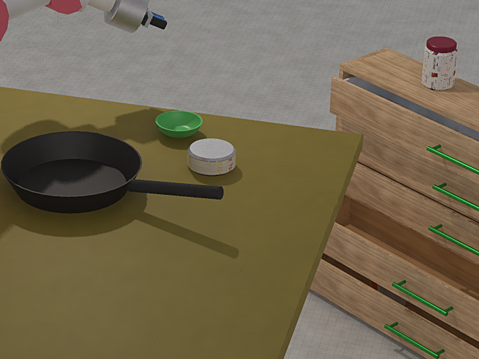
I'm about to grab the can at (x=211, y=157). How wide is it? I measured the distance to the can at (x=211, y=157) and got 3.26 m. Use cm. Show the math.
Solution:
Distance from the camera ≈ 326.0 cm (your figure)
Endpoints: (187, 157), (235, 157)
Apparent size = 235 - 187 = 48 px
Focal length ≈ 1530 px
Physical size = distance from the camera * apparent size / focal length = 326.0 * 48 / 1530 = 10.2 cm
